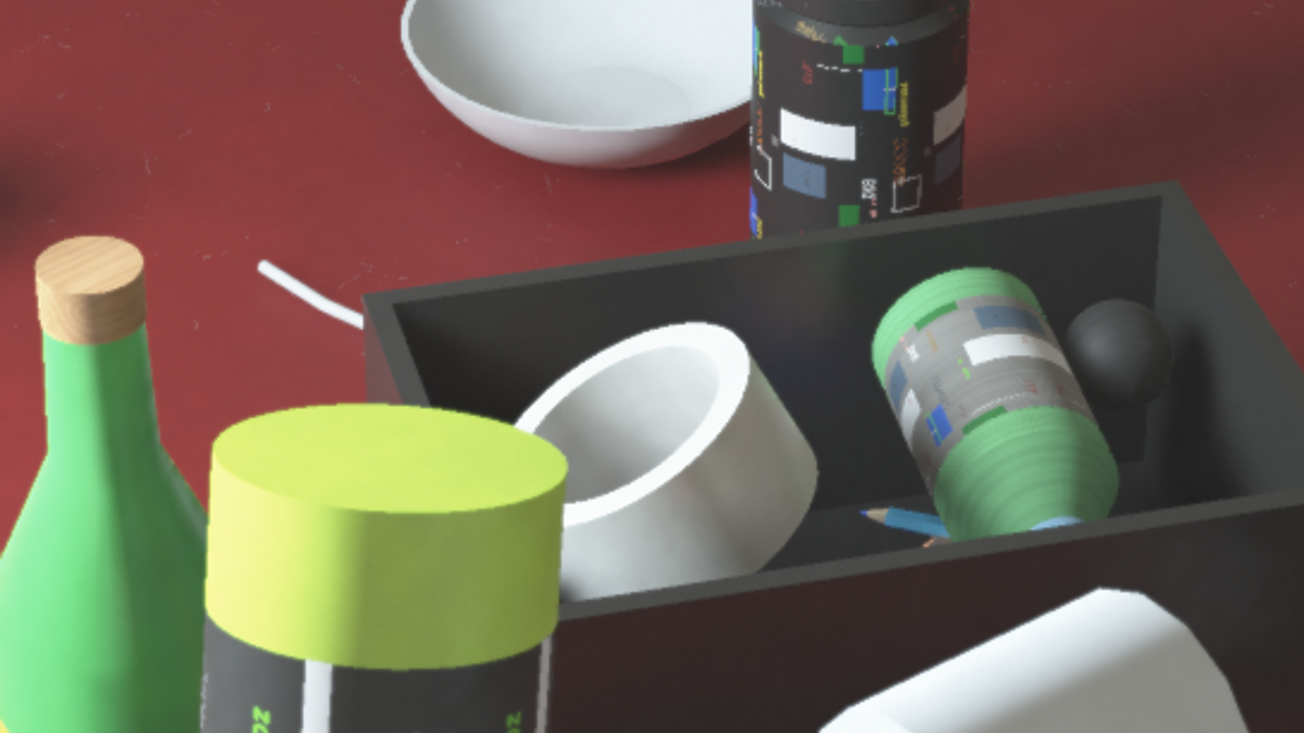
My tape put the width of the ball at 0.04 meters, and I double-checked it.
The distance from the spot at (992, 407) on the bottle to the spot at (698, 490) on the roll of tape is 0.15 meters.
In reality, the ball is 0.04 meters wide.
